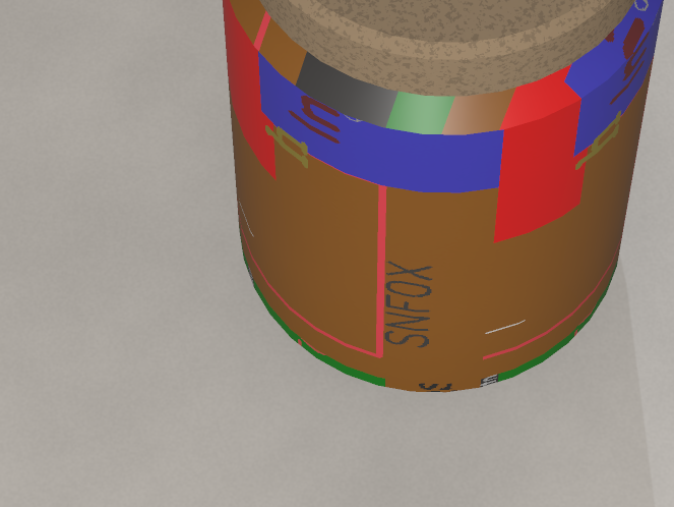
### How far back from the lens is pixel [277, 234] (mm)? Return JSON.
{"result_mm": 517}

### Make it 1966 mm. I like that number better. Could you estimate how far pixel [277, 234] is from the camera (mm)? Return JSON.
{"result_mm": 517}

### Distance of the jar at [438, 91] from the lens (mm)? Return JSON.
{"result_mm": 451}

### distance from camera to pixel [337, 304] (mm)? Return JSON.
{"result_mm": 521}

